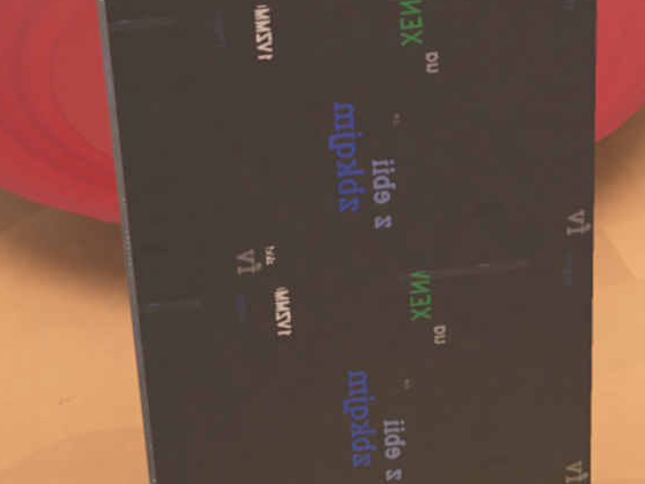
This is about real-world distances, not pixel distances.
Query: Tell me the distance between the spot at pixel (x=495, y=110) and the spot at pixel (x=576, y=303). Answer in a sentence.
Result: The segment joining the spot at pixel (x=495, y=110) and the spot at pixel (x=576, y=303) has a length of 4.2 centimetres.
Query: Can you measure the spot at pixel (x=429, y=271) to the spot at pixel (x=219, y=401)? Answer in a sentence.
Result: Between the spot at pixel (x=429, y=271) and the spot at pixel (x=219, y=401), the distance is 4.2 centimetres.
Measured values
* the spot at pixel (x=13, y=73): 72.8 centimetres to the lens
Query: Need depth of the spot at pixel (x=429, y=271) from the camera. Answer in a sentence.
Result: The z-distance from the camera to the spot at pixel (x=429, y=271) is 48.2 centimetres.
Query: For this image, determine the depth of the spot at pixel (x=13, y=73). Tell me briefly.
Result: The spot at pixel (x=13, y=73) sits 72.8 centimetres from the camera.
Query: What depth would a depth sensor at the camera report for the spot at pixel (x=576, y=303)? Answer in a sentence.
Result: The camera is separated from the spot at pixel (x=576, y=303) by 49 centimetres.
